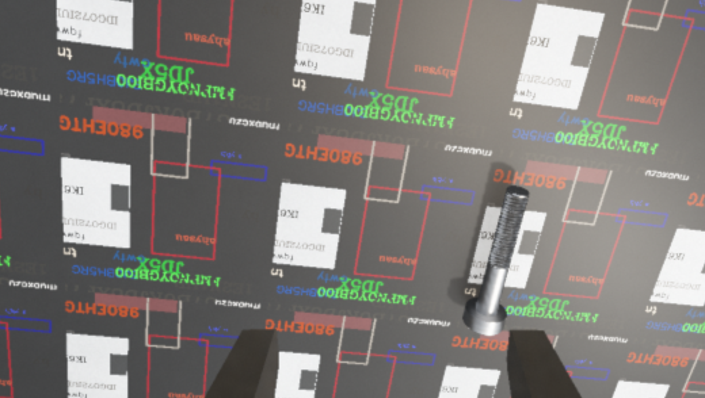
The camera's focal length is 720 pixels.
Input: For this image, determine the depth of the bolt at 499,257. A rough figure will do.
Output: Approximately 18 cm
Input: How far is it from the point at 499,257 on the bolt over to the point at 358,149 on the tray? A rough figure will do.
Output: Approximately 5 cm
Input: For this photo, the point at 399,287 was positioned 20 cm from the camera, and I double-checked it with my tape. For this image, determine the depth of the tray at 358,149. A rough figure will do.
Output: Approximately 18 cm
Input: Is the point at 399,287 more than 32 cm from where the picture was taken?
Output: No
